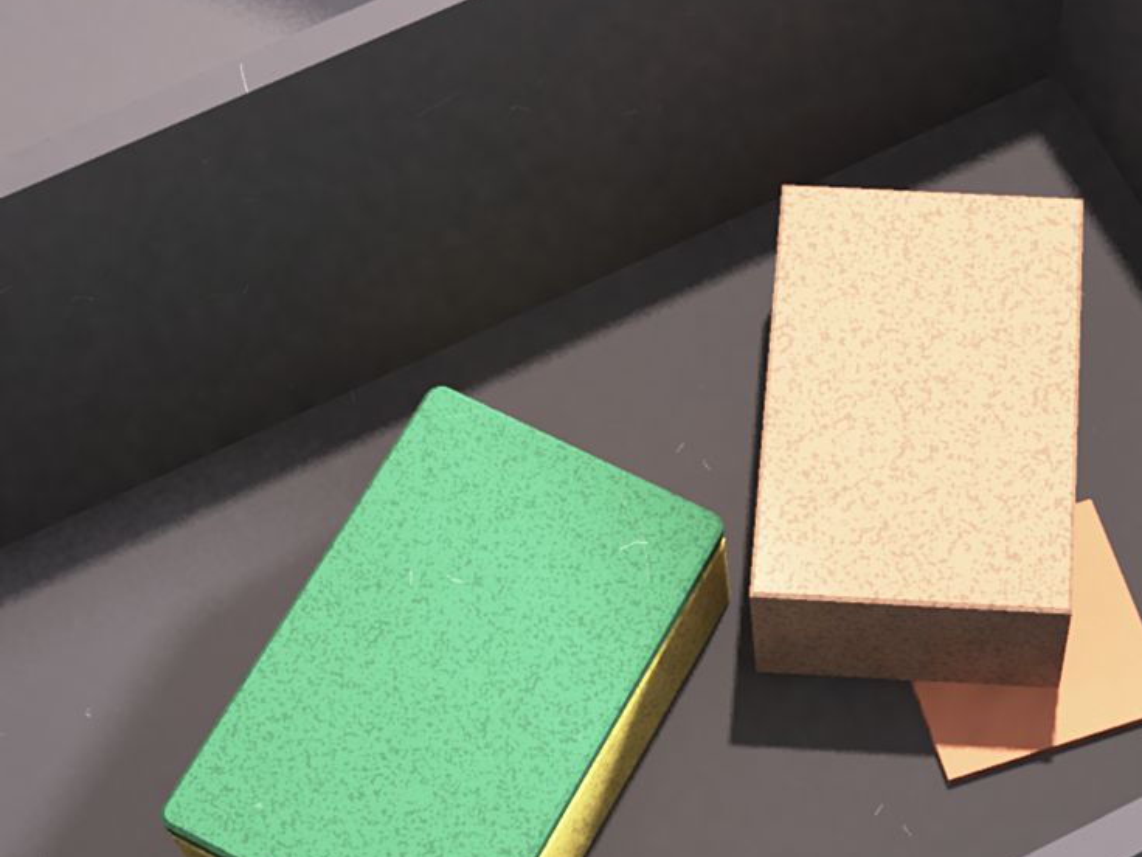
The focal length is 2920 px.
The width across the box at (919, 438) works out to 6 cm.
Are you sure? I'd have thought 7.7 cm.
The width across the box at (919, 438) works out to 6 cm.
